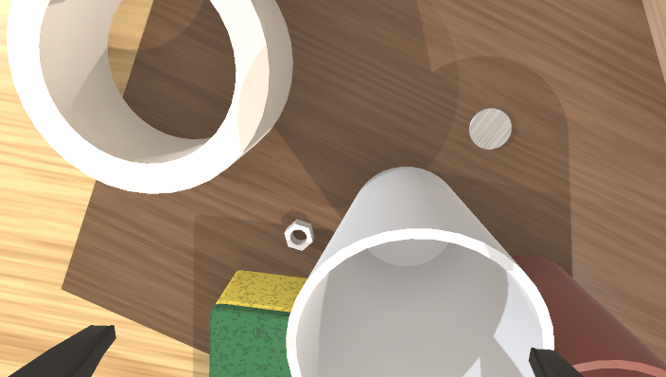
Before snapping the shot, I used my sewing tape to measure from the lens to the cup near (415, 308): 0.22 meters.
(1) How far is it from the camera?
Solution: 0.22 meters
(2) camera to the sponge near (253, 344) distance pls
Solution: 0.232 meters
